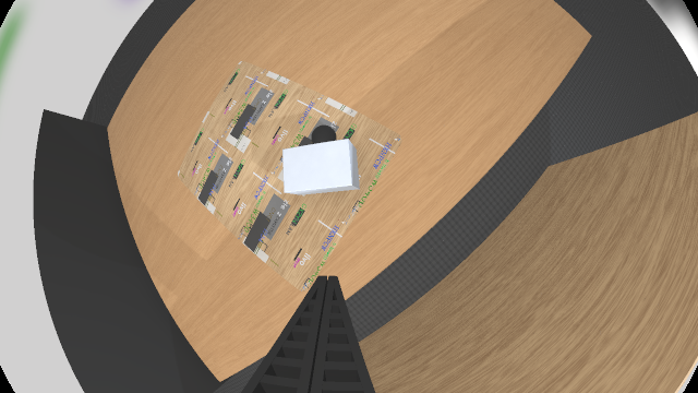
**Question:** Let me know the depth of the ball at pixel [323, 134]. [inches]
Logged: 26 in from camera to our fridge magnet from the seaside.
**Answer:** 14.8 in

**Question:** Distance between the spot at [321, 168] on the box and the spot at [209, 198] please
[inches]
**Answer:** 11.6 in

